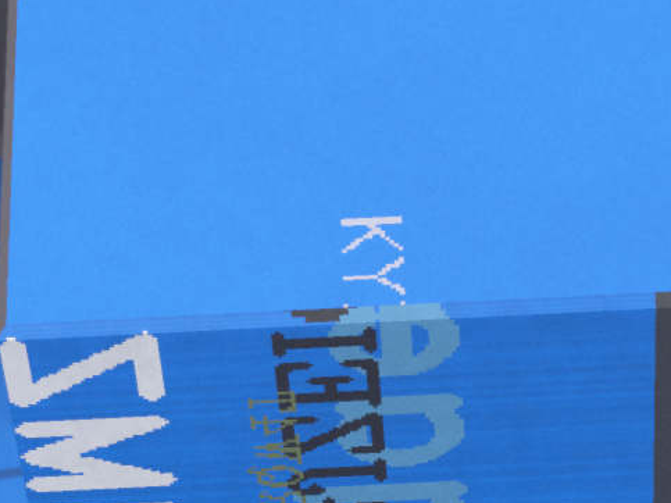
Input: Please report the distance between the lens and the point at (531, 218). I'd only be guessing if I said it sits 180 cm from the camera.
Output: Looks like 29 cm.
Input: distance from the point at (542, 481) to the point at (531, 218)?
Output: About 2.2 cm, straight-line.
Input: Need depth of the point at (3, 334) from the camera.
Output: Depth: 28.7 cm.
